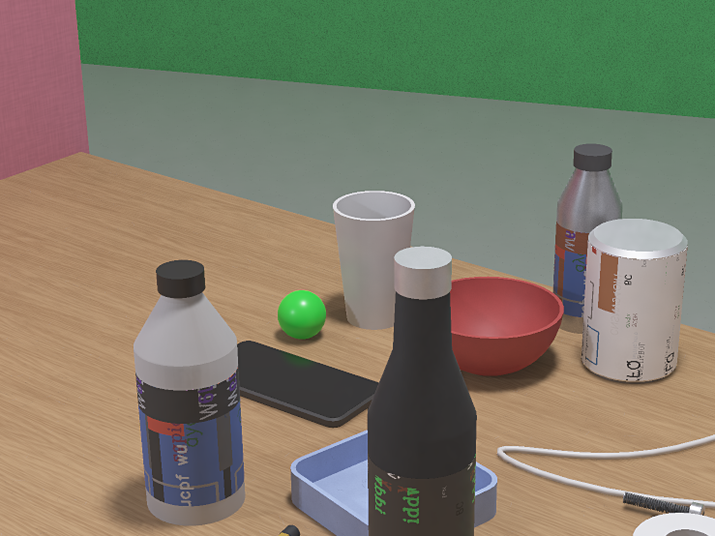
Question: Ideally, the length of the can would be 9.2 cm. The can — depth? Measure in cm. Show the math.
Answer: Real span ≈ 12.6 cm
Edge pixels: (625, 382), (640, 218)
Span in the image = √((640 - 625)² + (382 - 218)²) = 165 px
Focal length ≈ 1460 px
Depth = focal length · real span / span in the image = 1460 · 12.6 / 165 = 111.5 cm
